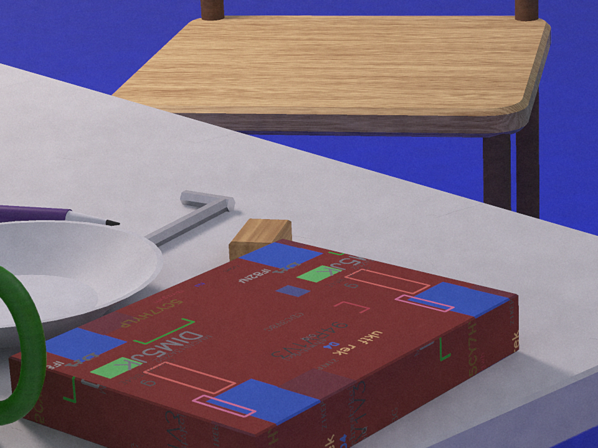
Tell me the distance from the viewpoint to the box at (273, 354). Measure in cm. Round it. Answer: 82 cm
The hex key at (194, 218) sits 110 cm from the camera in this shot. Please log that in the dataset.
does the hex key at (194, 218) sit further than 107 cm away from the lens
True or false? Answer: true
